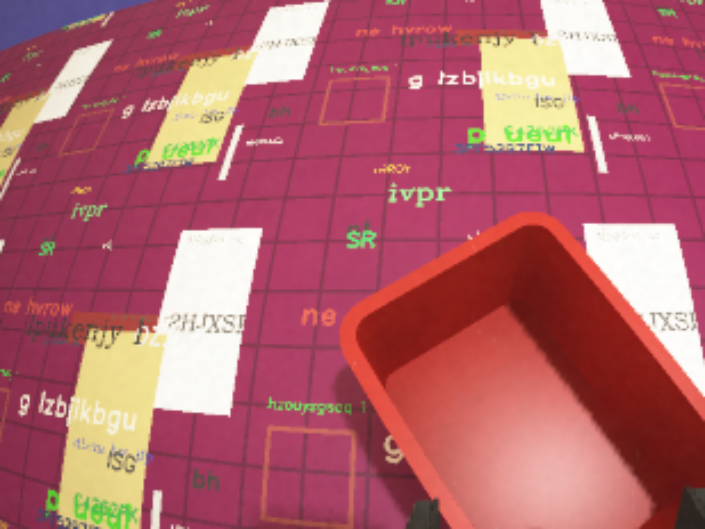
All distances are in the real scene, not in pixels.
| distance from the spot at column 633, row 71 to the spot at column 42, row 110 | 0.494 m |
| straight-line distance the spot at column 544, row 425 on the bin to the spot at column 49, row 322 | 0.286 m |
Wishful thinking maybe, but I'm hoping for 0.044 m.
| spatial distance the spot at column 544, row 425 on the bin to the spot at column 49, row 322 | 0.286 m |
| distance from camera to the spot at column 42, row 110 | 0.398 m |
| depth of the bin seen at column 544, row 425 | 0.193 m |
